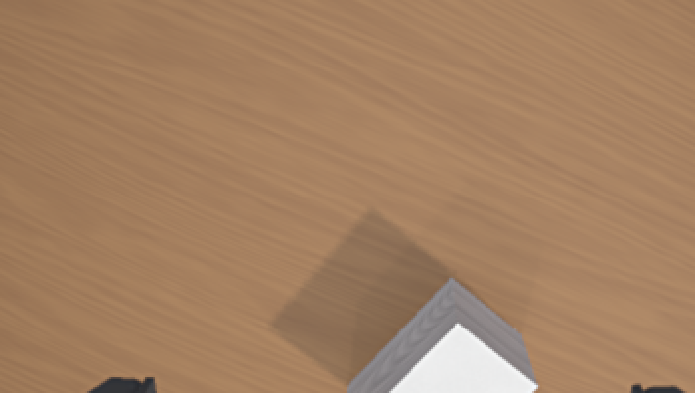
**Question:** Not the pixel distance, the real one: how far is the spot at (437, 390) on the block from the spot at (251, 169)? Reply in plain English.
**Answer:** It's about 8.8 cm.

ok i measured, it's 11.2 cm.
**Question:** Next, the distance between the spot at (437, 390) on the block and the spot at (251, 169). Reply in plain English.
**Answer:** I get 11.2 cm.

